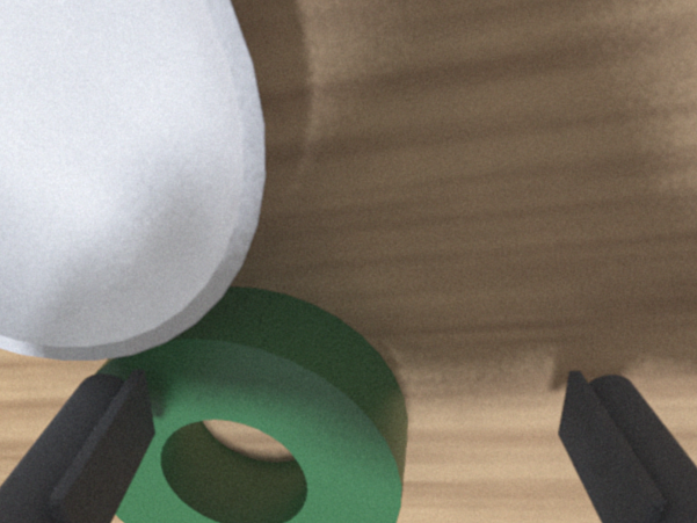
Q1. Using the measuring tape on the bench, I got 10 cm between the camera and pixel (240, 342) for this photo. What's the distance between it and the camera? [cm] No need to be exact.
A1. 10

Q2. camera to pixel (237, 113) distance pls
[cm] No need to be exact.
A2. 8

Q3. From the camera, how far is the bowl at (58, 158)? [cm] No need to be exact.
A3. 11

